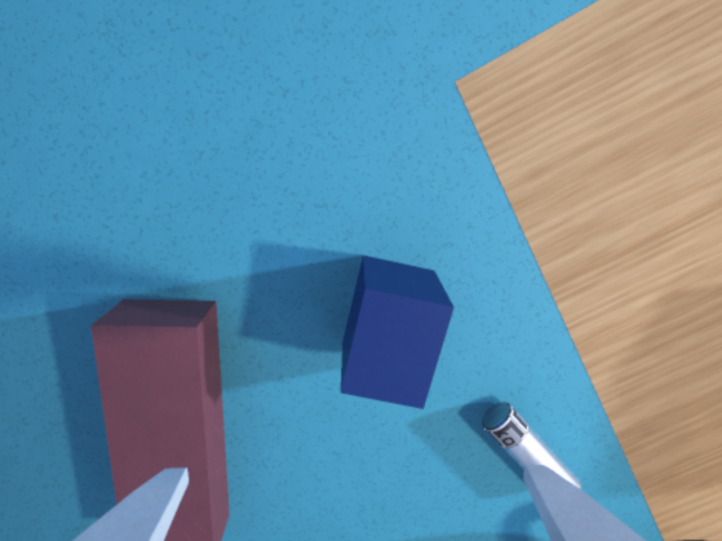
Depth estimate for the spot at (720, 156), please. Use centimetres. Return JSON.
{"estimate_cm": 18.9}

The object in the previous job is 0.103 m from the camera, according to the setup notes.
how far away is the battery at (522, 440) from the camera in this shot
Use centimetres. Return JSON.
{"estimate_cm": 20.6}

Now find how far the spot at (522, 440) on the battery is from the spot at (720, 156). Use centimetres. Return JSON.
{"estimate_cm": 12.9}

